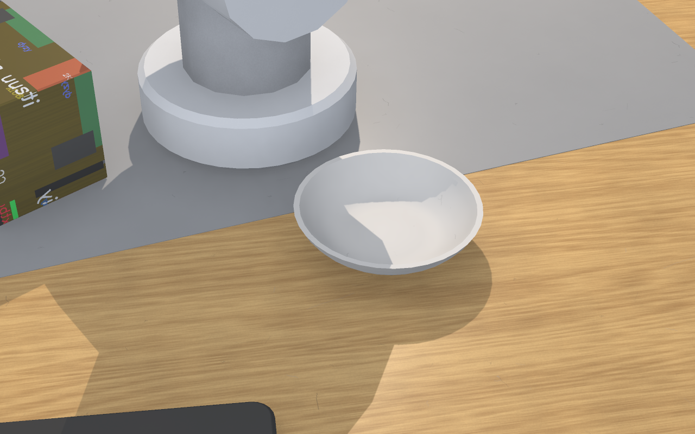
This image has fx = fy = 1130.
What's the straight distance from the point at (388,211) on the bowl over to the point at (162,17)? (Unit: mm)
258 millimetres
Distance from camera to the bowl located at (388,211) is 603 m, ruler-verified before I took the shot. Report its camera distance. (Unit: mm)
I think there's been a mix-up: it looks like 603 millimetres, not 603 m.
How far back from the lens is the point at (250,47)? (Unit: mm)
612 millimetres
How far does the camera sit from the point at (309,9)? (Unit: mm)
596 millimetres
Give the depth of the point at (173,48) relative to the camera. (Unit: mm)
669 millimetres
